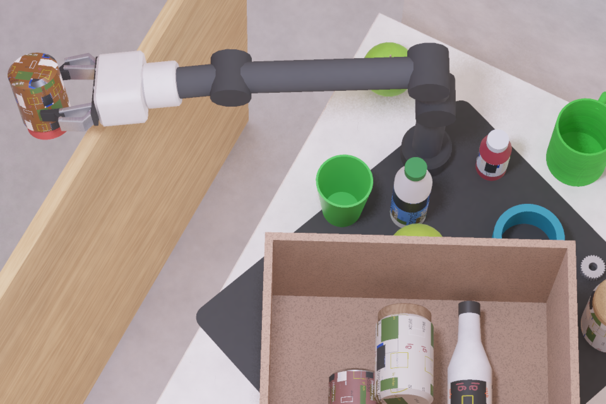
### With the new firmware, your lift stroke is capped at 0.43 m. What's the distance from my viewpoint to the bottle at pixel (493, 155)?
2.88 m

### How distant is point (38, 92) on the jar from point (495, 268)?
0.65 m

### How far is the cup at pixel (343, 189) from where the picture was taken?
2.92 m

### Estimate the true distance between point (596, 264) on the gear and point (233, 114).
0.88 m

